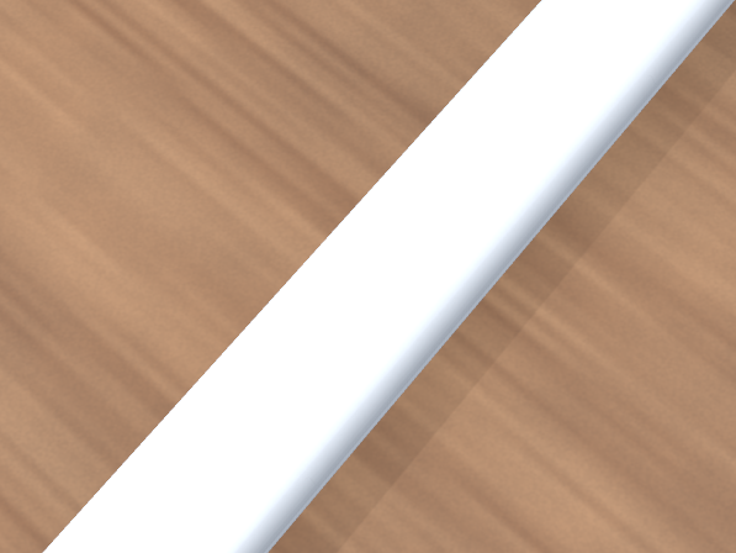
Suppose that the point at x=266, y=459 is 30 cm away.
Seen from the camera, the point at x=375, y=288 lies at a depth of 31 cm.
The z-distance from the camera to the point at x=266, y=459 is 30 cm.
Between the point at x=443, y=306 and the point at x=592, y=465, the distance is 3 cm.
